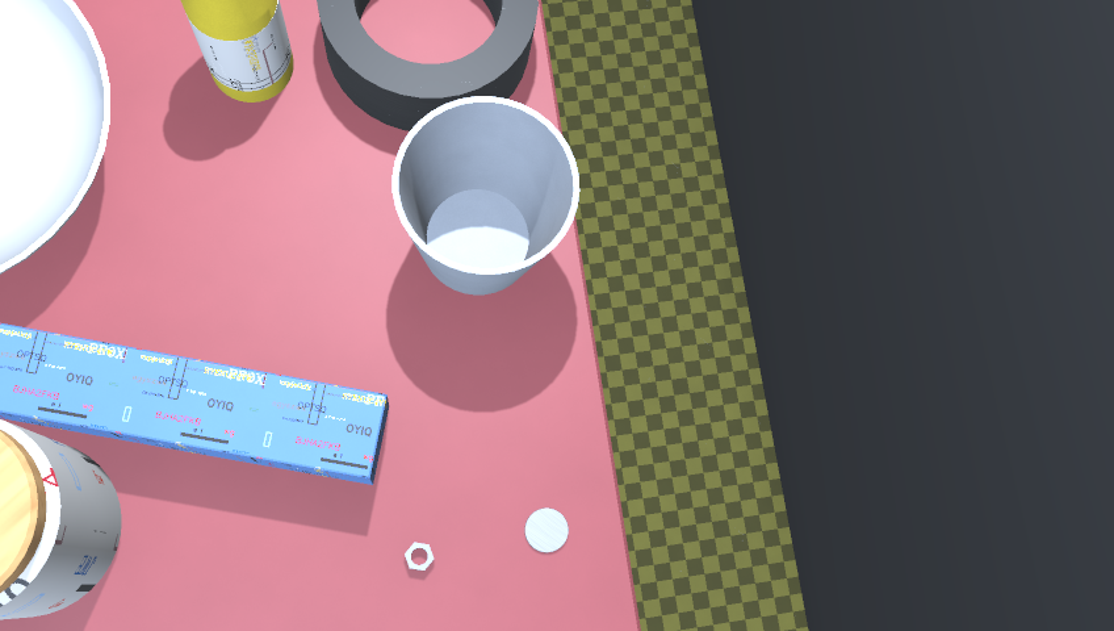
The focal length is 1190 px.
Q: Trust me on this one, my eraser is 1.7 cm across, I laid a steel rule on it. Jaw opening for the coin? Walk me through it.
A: Depth ≈ 60.2 cm
Opposite edges: (524, 529), (568, 529)
Size in pixels = 568 − 524 = 44 px
Real size = depth × size in pixels ÷ focal length = 60.2 × 44 ÷ 1190 = 2.2 cm
